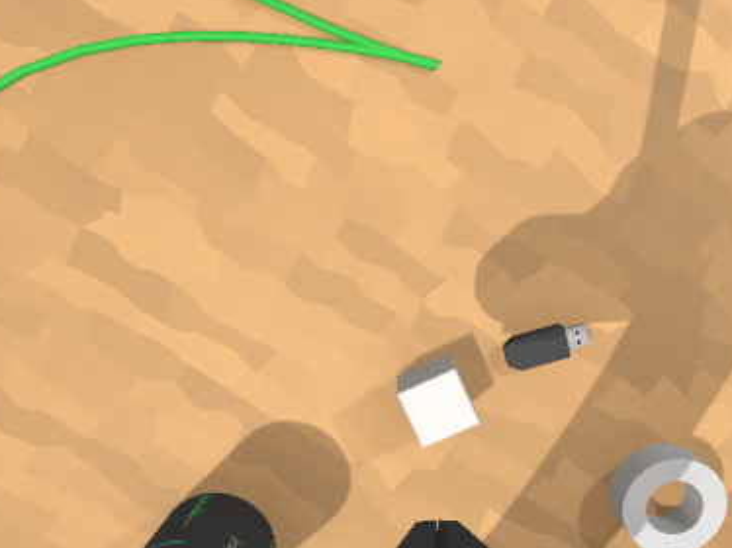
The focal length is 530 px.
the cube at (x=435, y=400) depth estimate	10.2 inches.
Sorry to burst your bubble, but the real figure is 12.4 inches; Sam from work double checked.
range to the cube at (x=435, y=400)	12.4 inches.
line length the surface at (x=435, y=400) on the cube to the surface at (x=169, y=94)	9.8 inches.
